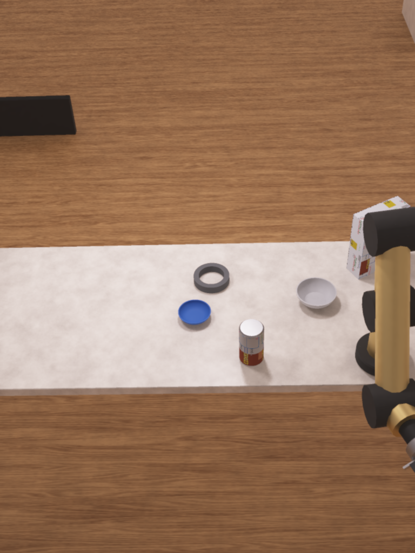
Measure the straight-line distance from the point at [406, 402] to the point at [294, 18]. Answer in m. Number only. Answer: 3.74
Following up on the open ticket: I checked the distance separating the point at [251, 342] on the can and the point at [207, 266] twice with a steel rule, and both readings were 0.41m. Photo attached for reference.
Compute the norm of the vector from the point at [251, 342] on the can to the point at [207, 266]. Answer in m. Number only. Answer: 0.41
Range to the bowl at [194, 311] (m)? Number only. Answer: 2.16
